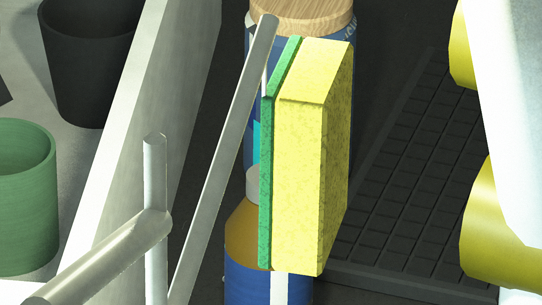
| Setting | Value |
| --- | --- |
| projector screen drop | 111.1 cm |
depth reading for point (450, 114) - 170.8 cm
